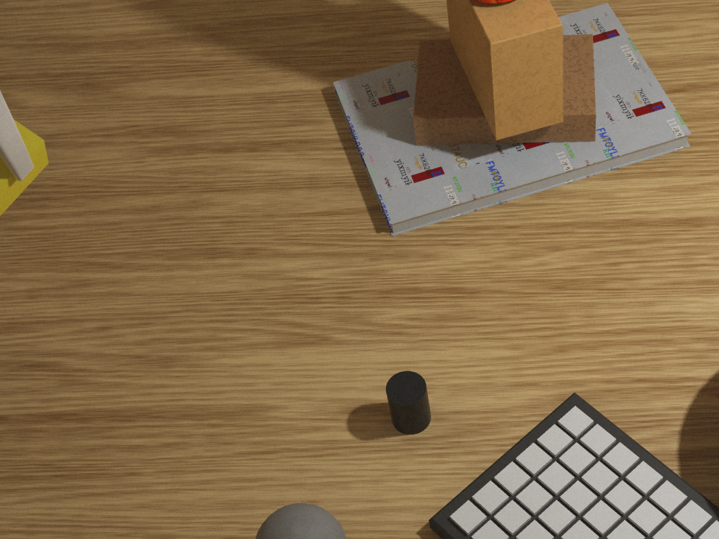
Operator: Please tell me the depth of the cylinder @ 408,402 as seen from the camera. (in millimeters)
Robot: 823 millimetres
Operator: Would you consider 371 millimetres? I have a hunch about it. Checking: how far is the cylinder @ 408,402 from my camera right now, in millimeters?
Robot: 823 millimetres
